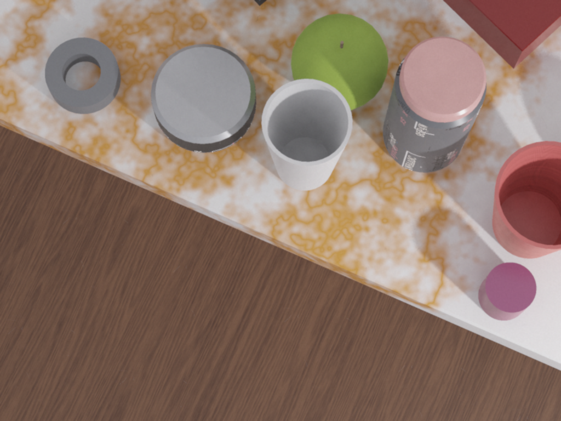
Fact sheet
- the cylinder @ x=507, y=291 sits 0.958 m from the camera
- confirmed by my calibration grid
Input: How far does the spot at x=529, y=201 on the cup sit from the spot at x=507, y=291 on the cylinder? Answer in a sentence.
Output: It comes to 0.083 m.
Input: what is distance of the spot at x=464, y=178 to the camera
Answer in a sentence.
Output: It's 1.014 m away.
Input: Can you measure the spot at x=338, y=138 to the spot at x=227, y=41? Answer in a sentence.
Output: I get 0.135 m.
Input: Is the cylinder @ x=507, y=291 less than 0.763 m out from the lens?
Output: No
